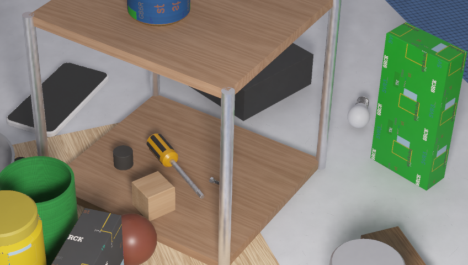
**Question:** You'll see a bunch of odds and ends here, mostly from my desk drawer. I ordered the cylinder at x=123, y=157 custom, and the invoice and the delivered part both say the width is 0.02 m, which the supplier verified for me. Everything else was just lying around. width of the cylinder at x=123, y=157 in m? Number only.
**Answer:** 0.02

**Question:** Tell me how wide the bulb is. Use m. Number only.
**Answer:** 0.02

